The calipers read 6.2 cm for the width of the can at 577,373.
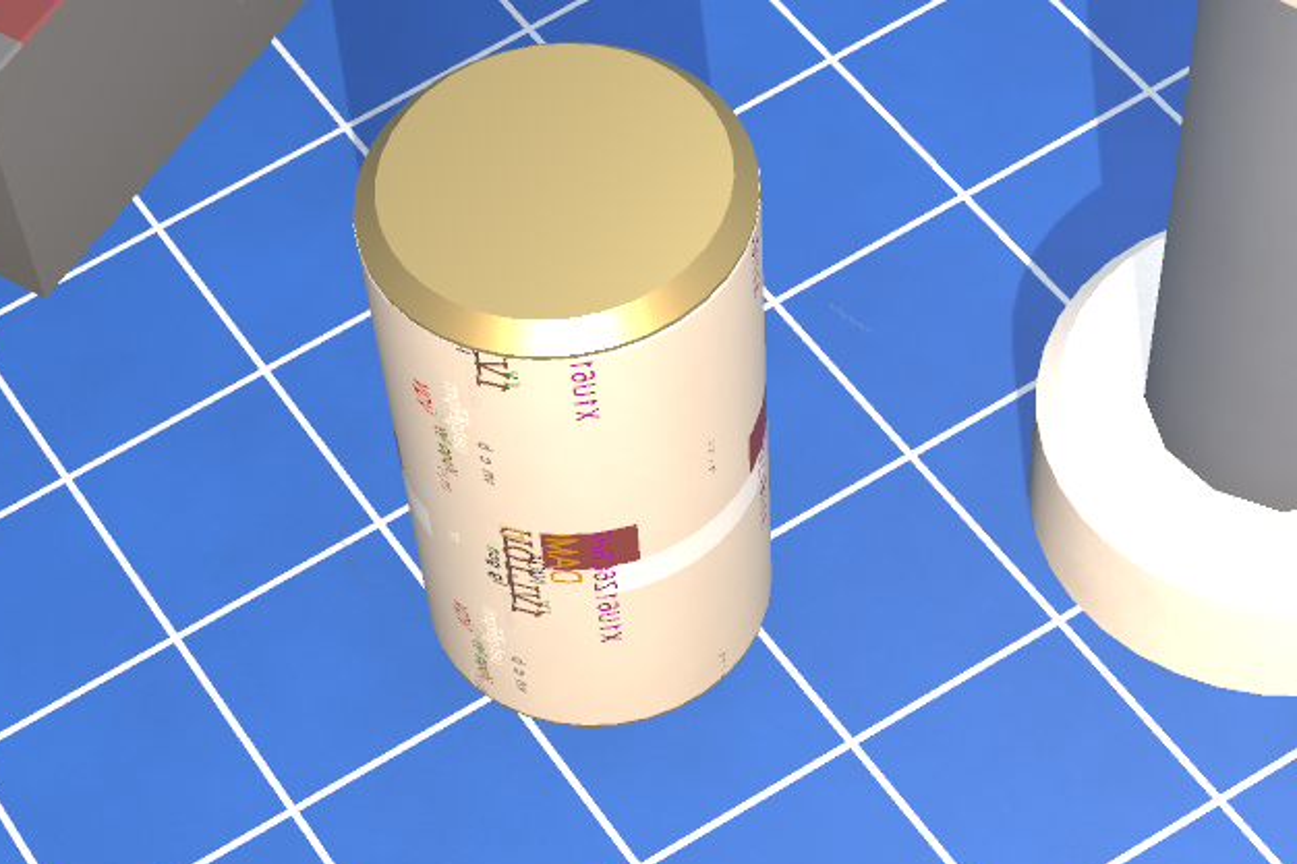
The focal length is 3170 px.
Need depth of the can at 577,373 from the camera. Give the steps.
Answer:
Real size ≈ 6.2 cm (as stated)
Edge pixels: (386, 390), (765, 379)
Size in the image = sqrt((765 - 386)^2 + (390 - 379)^2) = 379 px
Depth = focal length * real size / size in the image = 3170 * 6.2 / 379 = 51.9 cm
